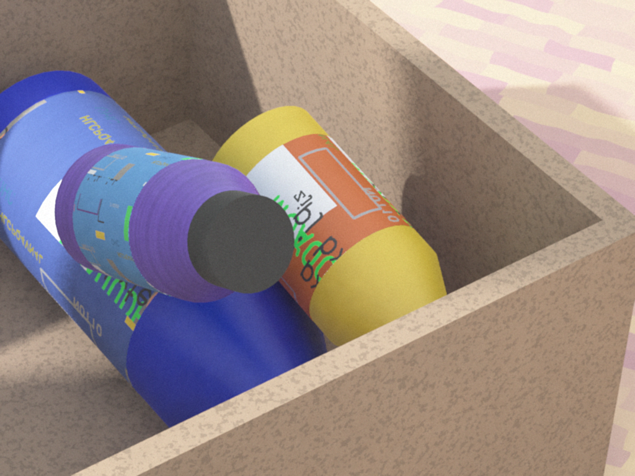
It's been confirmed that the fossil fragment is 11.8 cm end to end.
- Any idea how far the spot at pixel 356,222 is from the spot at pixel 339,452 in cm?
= 8.9
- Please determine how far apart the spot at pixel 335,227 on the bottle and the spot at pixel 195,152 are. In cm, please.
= 19.3
